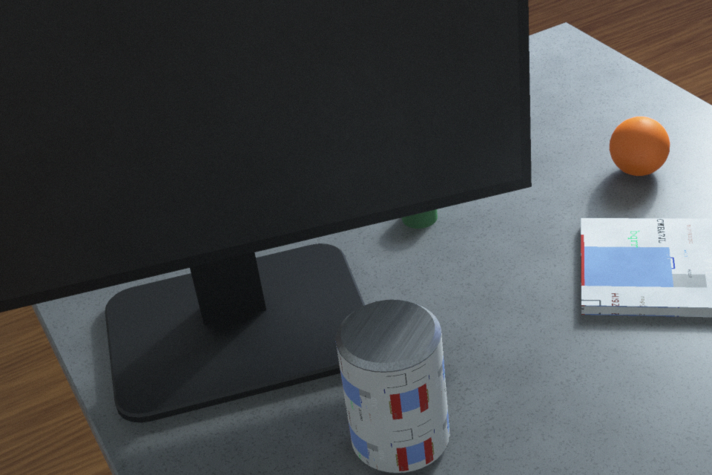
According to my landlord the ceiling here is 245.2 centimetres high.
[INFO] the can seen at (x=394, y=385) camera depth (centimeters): 76.1
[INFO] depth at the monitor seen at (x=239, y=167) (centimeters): 87
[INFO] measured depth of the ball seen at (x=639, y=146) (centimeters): 105
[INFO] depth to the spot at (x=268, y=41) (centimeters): 81.6
